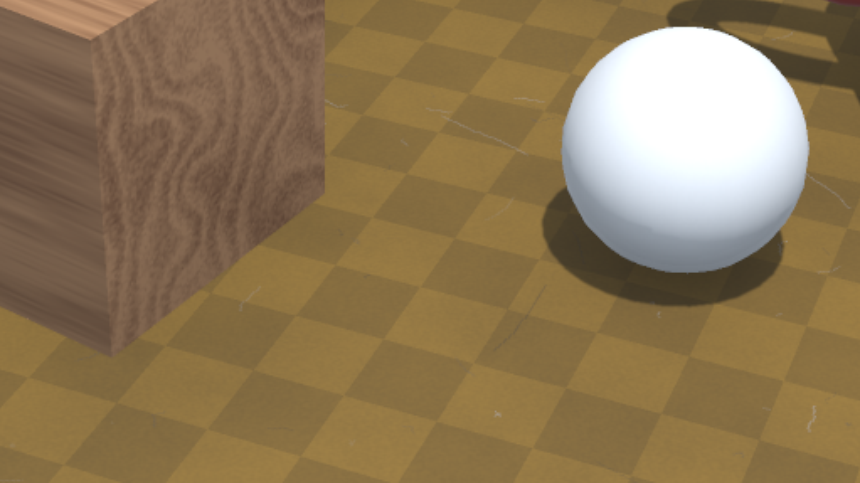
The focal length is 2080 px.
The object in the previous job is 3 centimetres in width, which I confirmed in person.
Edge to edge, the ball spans 4 centimetres.
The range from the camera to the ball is 34 centimetres.
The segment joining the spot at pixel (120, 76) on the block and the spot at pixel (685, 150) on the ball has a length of 9 centimetres.
